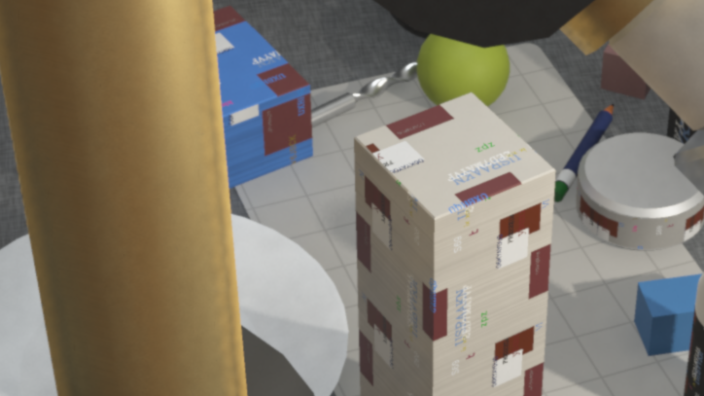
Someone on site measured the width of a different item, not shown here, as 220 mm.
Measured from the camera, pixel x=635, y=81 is 1359 mm away.
